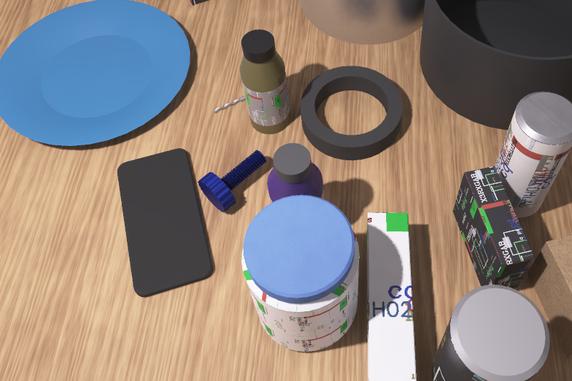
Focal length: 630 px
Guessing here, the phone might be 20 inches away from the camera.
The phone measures 2.7 inches across.
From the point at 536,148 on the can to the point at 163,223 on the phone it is 13.4 inches.
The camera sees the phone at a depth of 23 inches.
